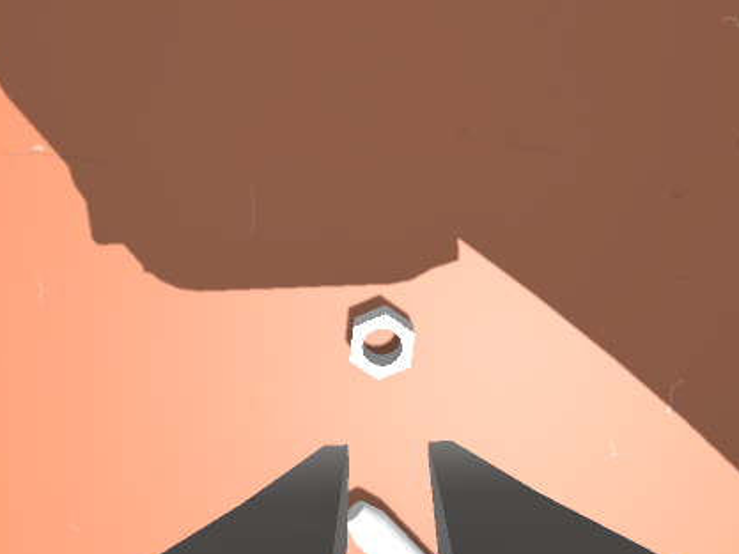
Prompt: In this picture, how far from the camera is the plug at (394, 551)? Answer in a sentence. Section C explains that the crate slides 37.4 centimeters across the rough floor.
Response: The depth of the plug at (394, 551) is 20.3 centimeters.

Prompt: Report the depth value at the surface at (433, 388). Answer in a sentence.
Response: The depth of the surface at (433, 388) is 20.2 centimeters.

